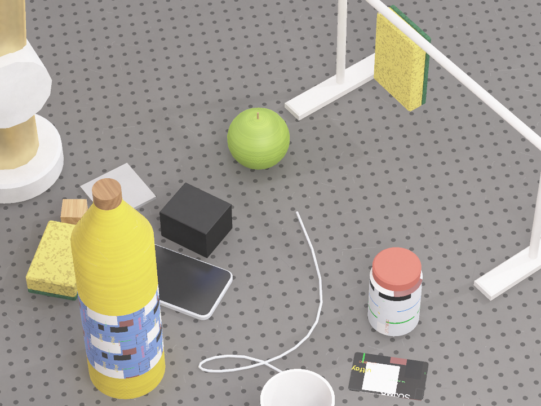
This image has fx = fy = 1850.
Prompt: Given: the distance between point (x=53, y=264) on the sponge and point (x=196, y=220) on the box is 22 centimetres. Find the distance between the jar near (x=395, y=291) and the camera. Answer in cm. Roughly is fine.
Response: Approximately 259 centimetres

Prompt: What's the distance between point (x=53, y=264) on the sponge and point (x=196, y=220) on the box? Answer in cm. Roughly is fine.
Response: 22 centimetres

